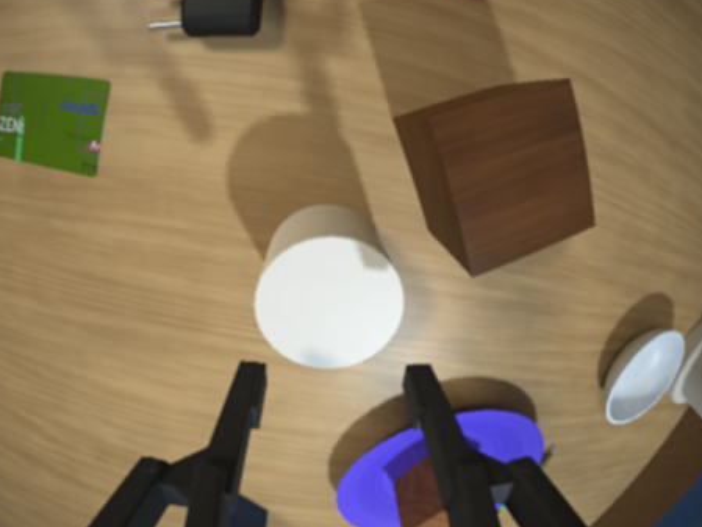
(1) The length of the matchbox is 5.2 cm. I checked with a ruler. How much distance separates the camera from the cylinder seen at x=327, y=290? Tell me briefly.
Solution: Roughly 14.7 cm.
